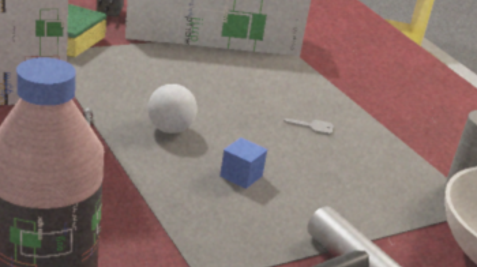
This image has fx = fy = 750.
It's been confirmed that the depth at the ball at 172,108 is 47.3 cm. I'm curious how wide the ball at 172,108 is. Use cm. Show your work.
Distance ≈ 47.3 cm, as given
Edges: (155, 91), (189, 124)
Span in the image = sqrt((189 - 155)^2 + (124 - 91)^2) = 47 px
Actual span = distance * span in the image / focal length = 47.3 * 47 / 750 = 3.0 cm
